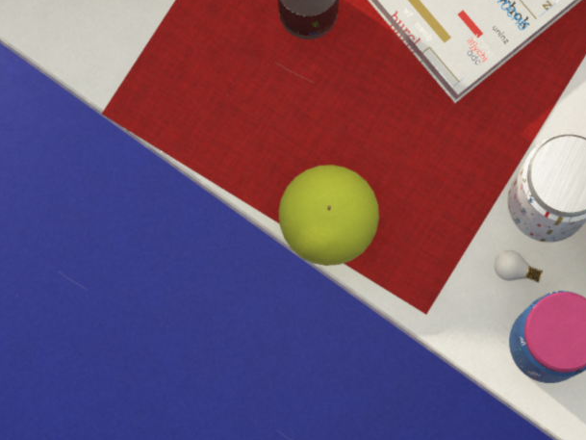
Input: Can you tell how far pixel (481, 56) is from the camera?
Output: approximately 1.68m
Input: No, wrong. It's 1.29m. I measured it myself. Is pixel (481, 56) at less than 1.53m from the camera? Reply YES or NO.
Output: YES
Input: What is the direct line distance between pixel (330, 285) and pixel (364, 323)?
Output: approximately 0.05m
